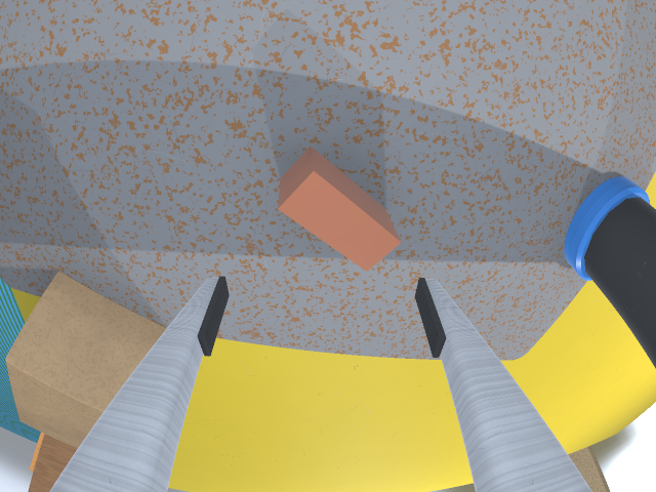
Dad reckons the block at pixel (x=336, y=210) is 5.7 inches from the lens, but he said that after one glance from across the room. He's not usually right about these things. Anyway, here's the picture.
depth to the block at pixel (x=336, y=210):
5.8 inches
